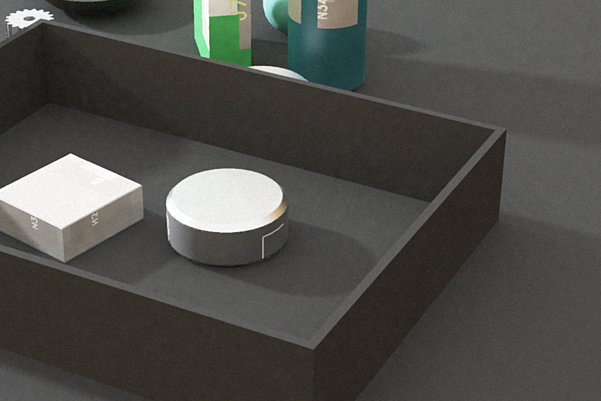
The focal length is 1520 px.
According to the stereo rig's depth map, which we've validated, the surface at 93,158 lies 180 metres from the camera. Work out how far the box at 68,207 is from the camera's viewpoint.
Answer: That's 1.053 metres.
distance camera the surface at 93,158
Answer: About 1.173 metres, going by the photo. Is 180 metres a typo?
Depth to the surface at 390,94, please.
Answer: The surface at 390,94 sits about 1.282 metres away.
